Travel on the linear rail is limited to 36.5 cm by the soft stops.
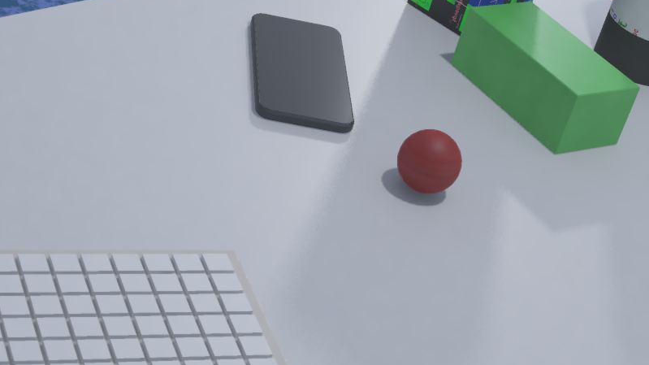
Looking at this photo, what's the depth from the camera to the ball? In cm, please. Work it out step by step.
Actual span ≈ 4.4 cm
Opposite edges: (397, 161), (461, 161)
Span in pixels = 461 - 397 = 64 px
Focal length ≈ 1620 px
Depth = focal length × actual span / span in pixels = 1620 × 4.4 / 64 = 111.4 cm
